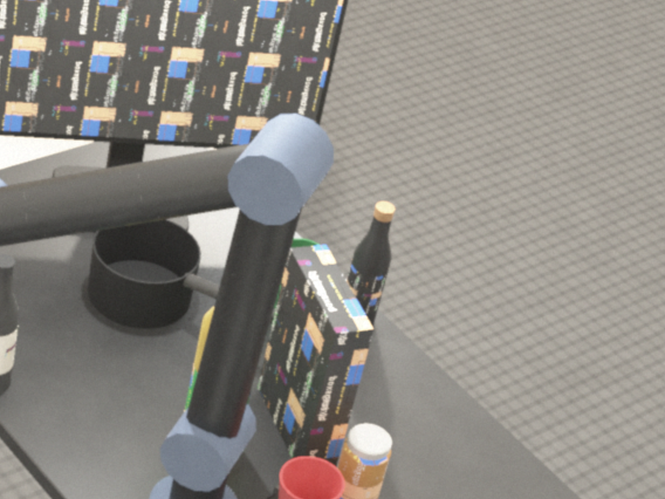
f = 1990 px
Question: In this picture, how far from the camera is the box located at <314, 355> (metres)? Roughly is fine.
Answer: Depth: 2.8m.

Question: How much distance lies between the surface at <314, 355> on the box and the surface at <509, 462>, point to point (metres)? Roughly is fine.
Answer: Around 0.4m.

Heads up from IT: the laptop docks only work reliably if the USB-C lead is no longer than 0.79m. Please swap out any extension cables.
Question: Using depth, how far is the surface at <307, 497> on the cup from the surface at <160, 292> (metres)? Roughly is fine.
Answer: They're about 0.4m apart.

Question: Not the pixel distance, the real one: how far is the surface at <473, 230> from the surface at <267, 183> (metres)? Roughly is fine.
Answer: 2.7m or so.

